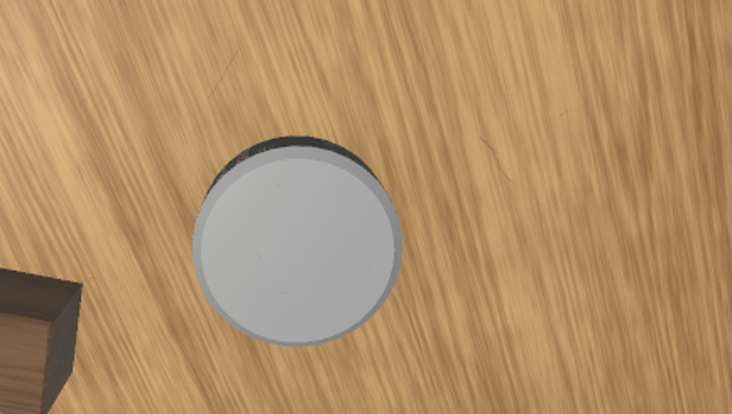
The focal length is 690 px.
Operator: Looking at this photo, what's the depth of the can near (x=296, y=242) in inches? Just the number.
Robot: 10.6
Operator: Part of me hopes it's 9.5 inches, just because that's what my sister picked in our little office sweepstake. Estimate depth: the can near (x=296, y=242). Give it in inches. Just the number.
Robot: 10.6
